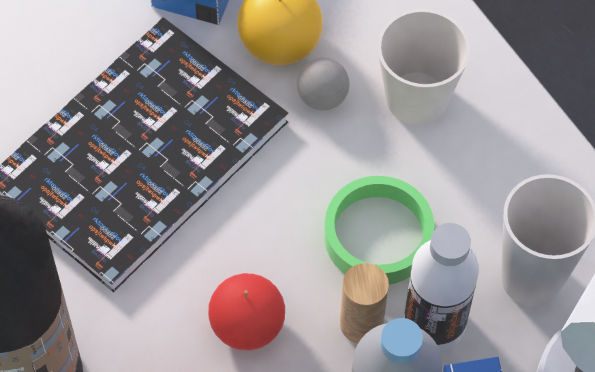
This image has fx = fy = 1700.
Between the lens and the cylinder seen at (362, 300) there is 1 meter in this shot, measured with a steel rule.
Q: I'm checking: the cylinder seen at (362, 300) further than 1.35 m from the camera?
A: No
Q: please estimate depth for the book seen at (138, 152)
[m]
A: About 1.1 m
